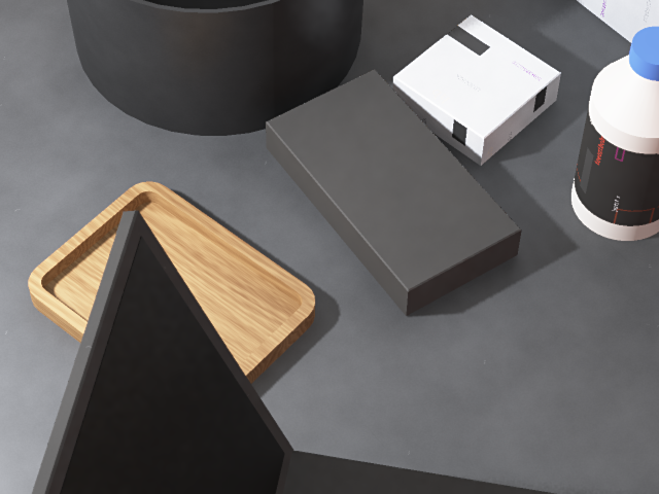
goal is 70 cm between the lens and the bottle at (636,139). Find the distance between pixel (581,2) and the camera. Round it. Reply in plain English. Pixel (581,2) sits about 116 cm away.
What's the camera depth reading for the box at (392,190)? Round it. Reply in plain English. Somewhere near 103 cm.
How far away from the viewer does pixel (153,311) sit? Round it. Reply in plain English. Looks like 79 cm.
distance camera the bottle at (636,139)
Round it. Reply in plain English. About 97 cm.
